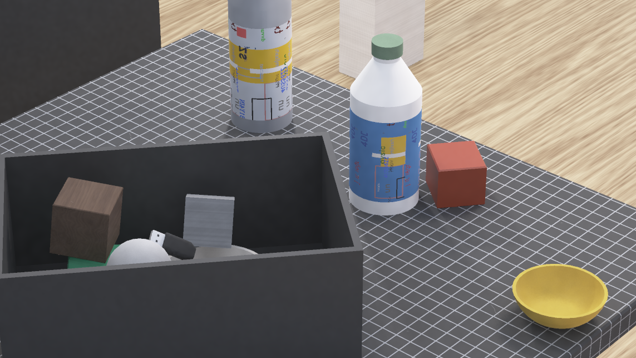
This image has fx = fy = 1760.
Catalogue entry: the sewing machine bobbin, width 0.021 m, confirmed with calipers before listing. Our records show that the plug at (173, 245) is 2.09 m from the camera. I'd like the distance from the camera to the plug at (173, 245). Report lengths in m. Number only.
2.09
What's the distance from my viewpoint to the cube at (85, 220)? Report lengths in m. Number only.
2.1
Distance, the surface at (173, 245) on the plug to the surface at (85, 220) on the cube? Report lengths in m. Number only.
0.11
